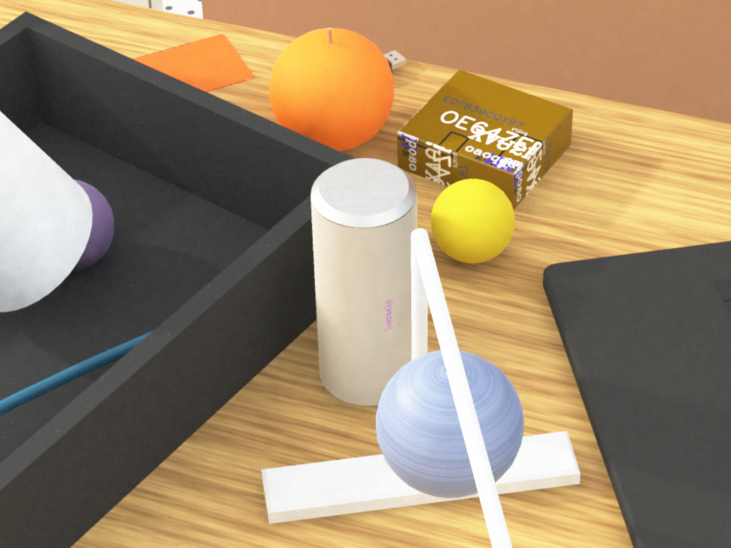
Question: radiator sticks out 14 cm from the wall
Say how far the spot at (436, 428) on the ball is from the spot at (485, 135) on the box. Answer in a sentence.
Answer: The segment joining the spot at (436, 428) on the ball and the spot at (485, 135) on the box has a length of 36.5 cm.

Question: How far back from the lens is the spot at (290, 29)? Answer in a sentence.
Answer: The distance between the lens and the spot at (290, 29) is 183 cm.

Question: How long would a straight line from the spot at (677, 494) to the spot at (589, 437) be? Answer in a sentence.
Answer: Going straight from the spot at (677, 494) to the spot at (589, 437) covers 6.6 cm.

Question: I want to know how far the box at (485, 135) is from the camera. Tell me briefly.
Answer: The camera depth at the box at (485, 135) is 123 cm.

